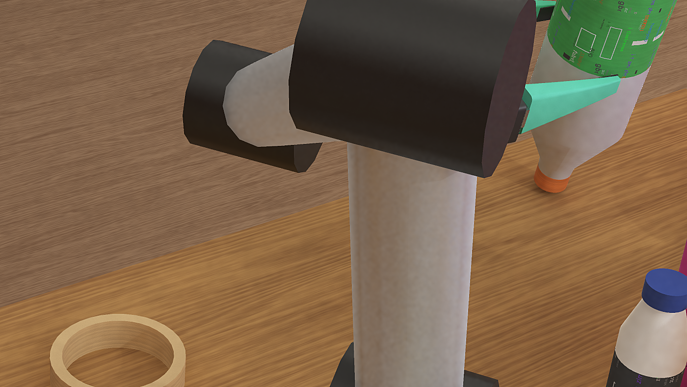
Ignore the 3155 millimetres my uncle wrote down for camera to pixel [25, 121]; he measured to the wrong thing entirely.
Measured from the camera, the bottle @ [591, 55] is 1157 millimetres away.
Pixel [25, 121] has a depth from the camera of 2631 millimetres.
